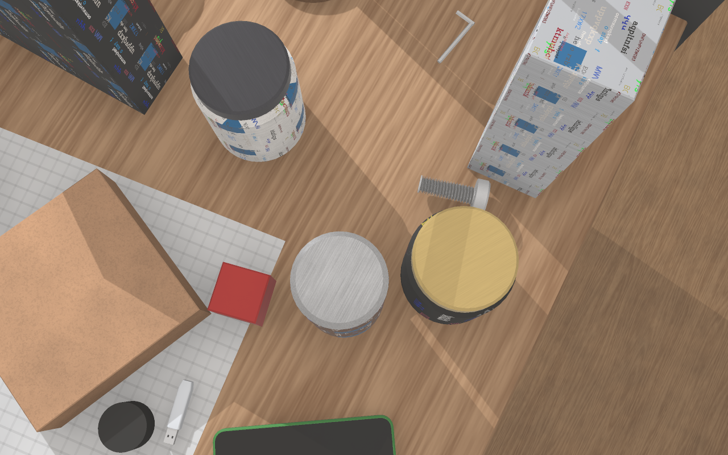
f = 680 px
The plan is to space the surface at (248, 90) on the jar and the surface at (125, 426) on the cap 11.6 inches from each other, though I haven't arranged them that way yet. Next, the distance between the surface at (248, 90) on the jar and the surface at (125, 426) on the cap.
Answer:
10.8 inches.
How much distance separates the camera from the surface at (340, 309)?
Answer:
17.6 inches.
